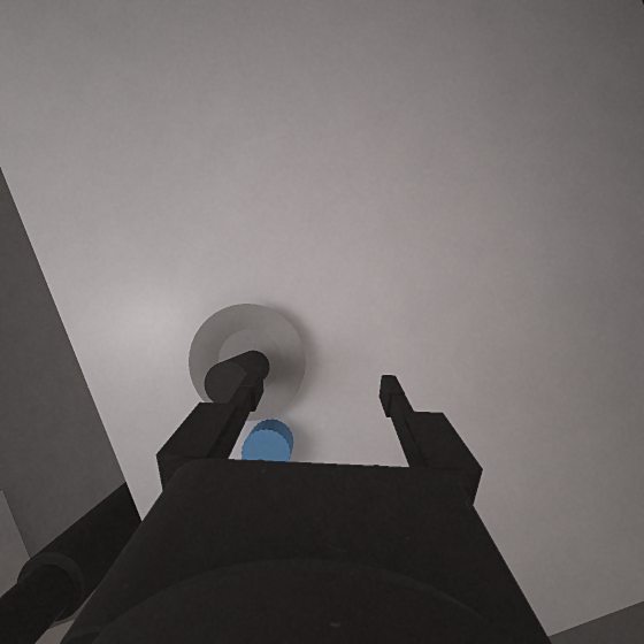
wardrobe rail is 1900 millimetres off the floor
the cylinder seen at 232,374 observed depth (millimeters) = 241
